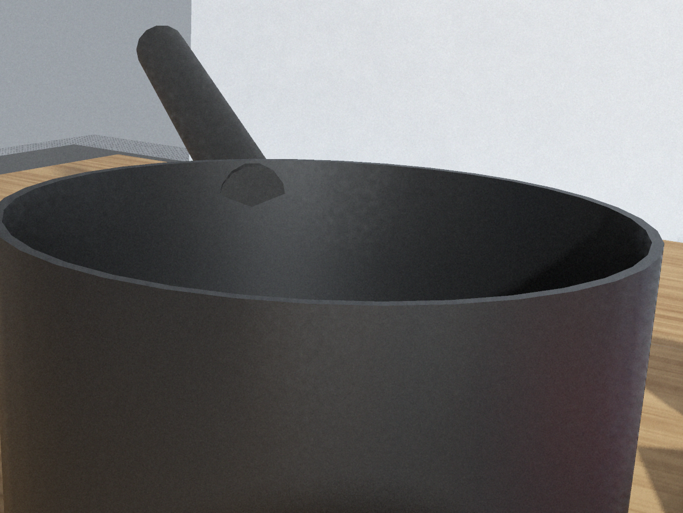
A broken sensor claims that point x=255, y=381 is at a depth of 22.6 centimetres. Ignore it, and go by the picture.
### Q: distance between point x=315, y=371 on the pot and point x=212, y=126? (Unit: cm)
20.3

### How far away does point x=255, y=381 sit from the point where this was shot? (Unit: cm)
25.3

